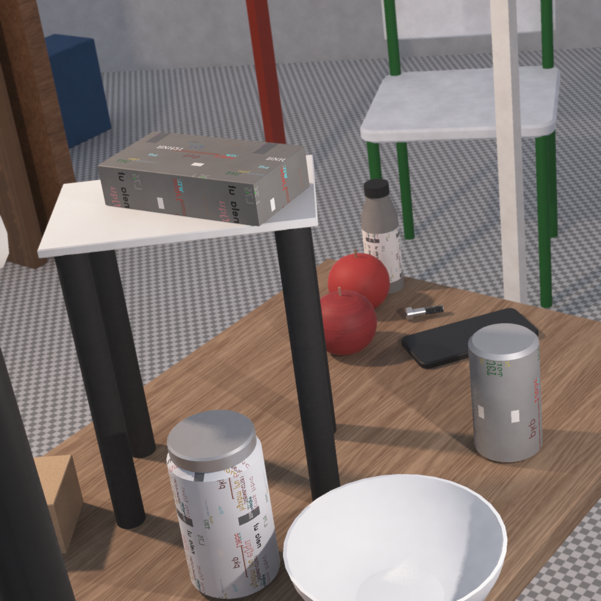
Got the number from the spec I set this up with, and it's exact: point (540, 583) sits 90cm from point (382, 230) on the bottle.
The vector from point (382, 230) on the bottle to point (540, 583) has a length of 90cm.
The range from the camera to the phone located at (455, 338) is 140.7cm.
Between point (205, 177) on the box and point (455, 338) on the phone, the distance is 47.2cm.
